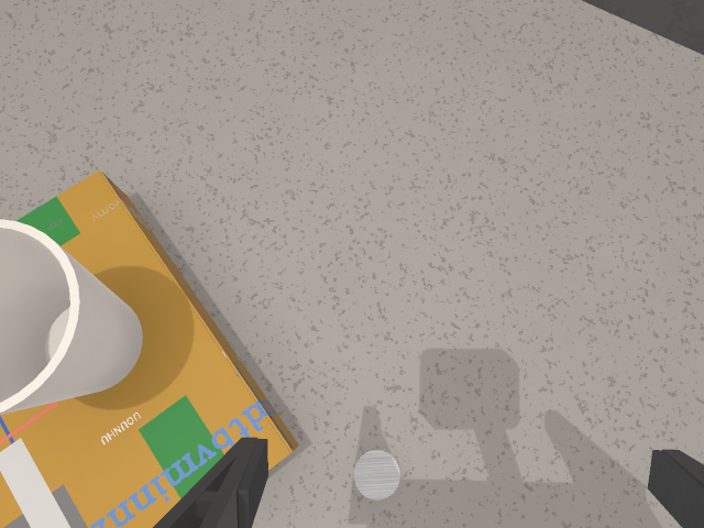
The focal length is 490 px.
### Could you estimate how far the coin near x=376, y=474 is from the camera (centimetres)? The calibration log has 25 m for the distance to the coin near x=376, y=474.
25 m can't be right. It looks like about 25 cm.

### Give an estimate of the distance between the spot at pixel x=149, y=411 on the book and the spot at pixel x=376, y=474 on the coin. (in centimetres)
~12 cm.

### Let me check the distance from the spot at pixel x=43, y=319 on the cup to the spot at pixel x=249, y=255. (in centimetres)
~11 cm.

